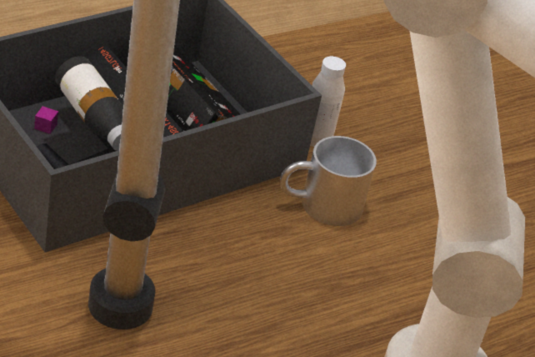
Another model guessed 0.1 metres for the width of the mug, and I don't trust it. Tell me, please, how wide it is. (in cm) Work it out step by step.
Distance ≈ 171.0 cm
Endpoints: (305, 211), (365, 145)
Size in pixels = sqrt((365 - 305)^2 + (211 - 145)^2) = 89 px
Focal length ≈ 1370 px
Real size = distance * size in pixels / focal length = 171.0 * 89 / 1370 = 11.1 cm
